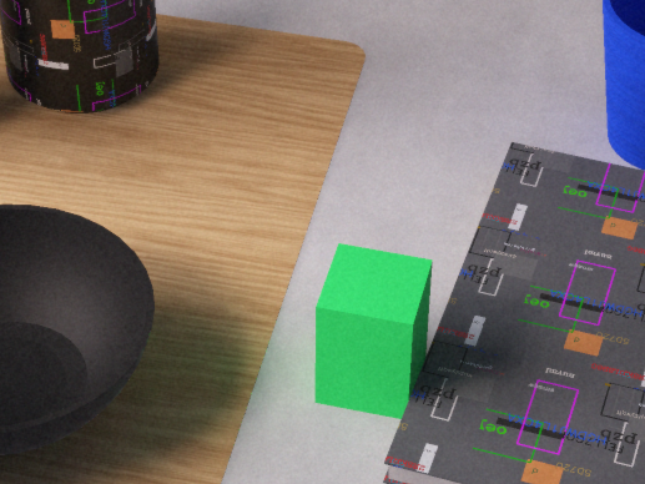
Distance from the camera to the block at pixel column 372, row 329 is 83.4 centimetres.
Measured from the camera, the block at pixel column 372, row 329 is 83.4 centimetres away.
